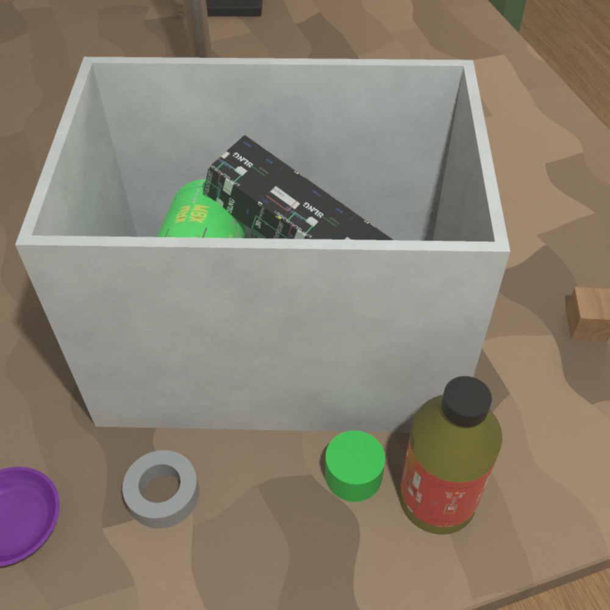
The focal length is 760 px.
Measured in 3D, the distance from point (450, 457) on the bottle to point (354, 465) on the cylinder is 105 millimetres.
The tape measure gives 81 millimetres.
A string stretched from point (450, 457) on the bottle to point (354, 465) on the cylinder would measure 81 millimetres.
